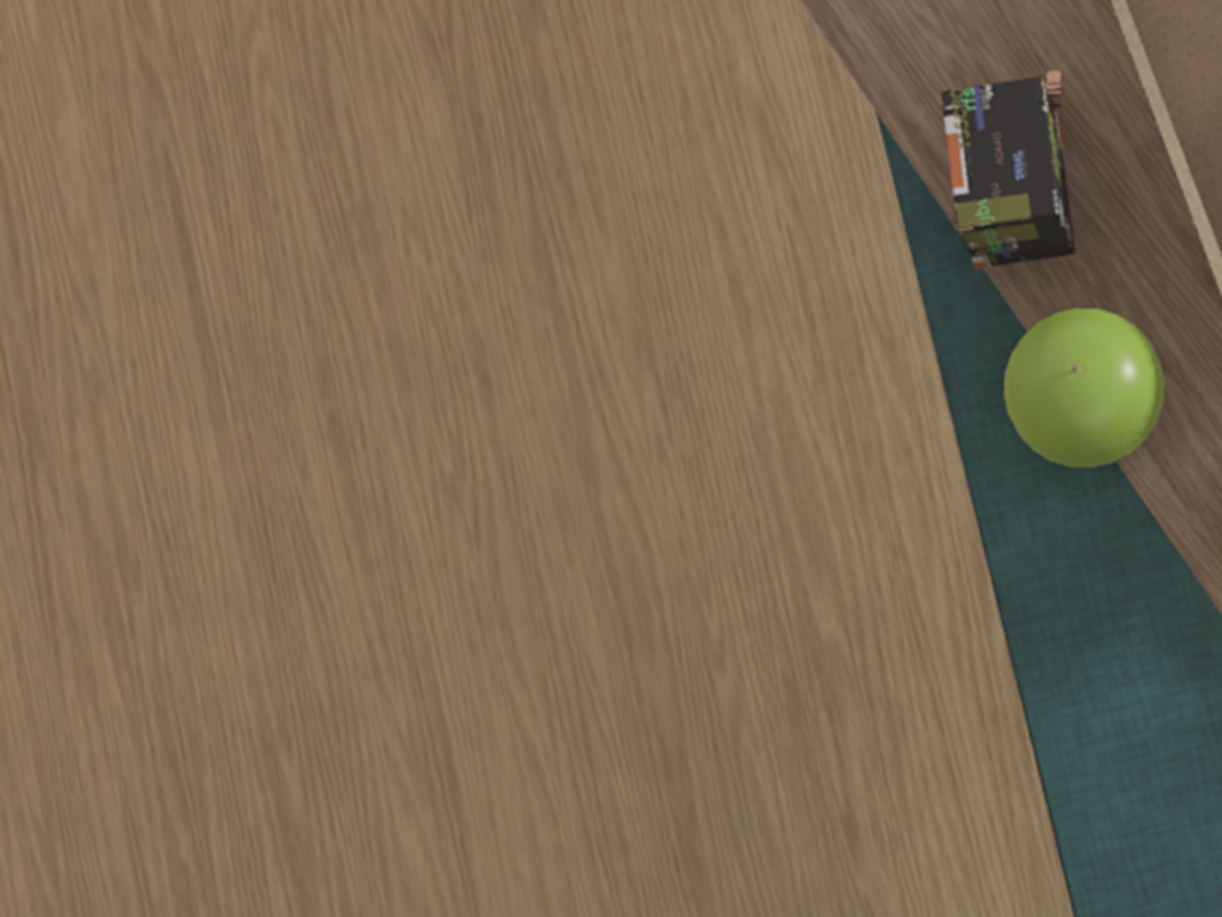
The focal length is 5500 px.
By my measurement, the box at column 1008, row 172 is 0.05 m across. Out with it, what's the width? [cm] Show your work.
Real size ≈ 5.0 cm (given)
So the width is 5.0 cm.
